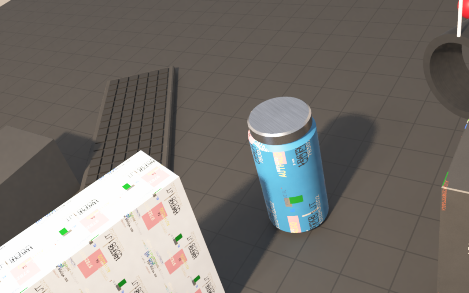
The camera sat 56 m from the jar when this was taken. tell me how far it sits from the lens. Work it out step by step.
56 m can't be right, so I'll go by the picture.
Physical size ≈ 7.0 cm
Endpoints: (257, 169), (321, 159)
Size in the image = sqrt((321 - 257)^2 + (169 - 159)^2) = 65 px
Focal length ≈ 520 px
Distance from the camera = focal length * physical size / size in the image = 520 * 7.0 / 65 = 56.0 cm
